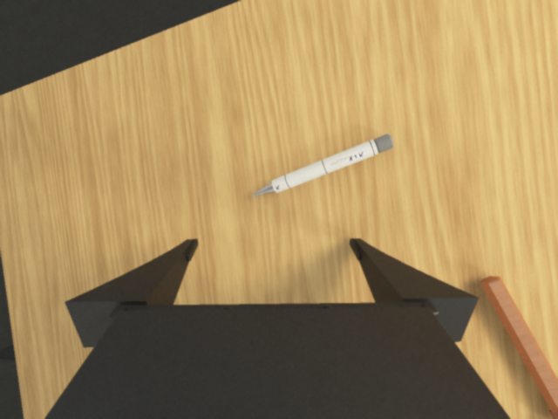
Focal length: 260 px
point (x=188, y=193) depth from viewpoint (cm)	19
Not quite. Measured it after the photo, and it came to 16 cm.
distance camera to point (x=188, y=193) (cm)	16
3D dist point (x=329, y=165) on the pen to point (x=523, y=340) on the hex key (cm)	11
